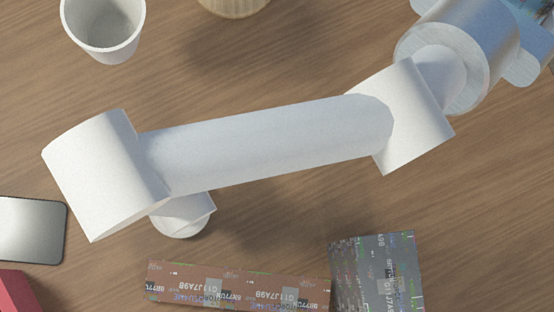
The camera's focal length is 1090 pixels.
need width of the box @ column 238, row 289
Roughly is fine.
4 cm or so.
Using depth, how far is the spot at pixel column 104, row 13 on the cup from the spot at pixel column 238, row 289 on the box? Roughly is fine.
34 cm
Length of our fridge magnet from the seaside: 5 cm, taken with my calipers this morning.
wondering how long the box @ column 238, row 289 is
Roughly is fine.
Somewhere around 20 cm.
